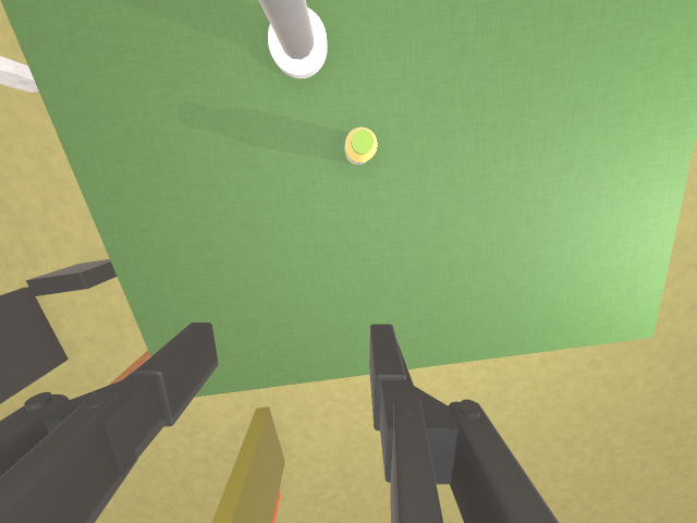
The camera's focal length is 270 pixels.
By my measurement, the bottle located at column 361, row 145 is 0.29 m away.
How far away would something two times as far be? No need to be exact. It works out to 0.58 m.
